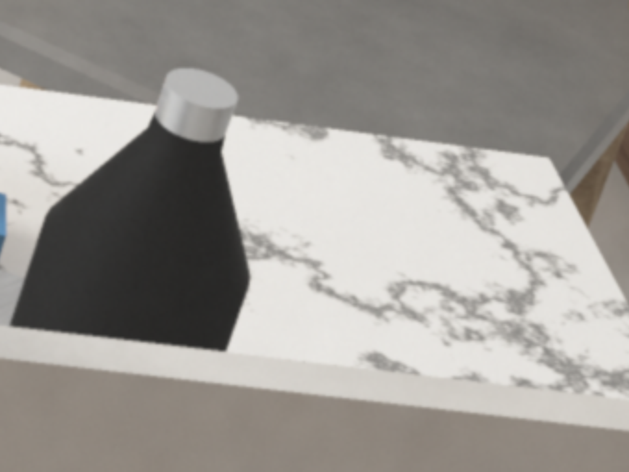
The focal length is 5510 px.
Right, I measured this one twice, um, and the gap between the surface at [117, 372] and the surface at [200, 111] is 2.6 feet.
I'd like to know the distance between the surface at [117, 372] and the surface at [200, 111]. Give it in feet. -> 2.6
